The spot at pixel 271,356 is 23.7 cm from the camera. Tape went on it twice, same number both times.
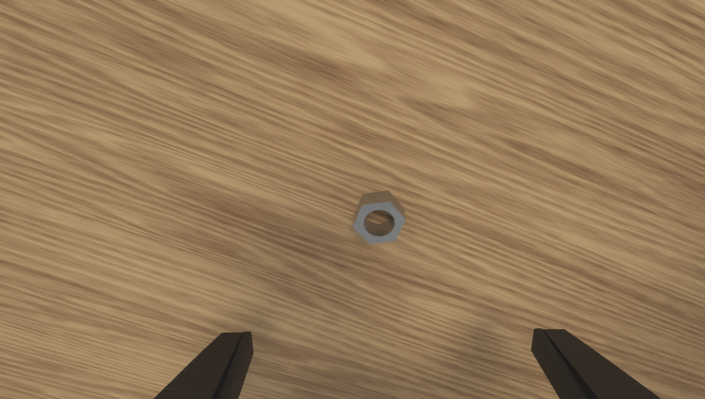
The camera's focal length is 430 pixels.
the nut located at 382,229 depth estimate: 18.8 cm
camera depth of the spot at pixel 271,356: 23.7 cm
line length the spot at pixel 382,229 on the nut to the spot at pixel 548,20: 10.1 cm
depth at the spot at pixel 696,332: 21.7 cm
